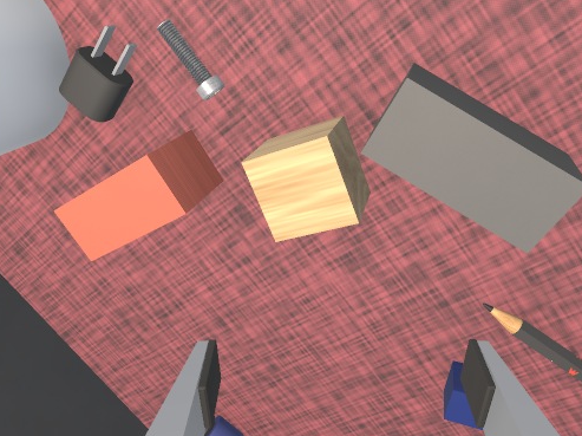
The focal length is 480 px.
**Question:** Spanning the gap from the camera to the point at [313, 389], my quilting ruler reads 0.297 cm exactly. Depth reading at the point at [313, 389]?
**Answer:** It looks closer to 0.297 m, so I'd double-check that 0.297 cm.

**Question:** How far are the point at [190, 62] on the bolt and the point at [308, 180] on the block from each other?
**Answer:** 0.079 m

